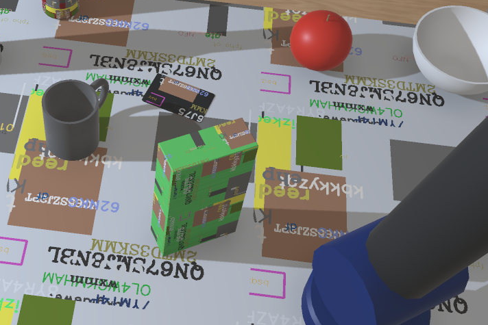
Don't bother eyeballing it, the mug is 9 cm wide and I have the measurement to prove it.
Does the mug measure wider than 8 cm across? Yep.
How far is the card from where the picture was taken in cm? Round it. 143 cm.
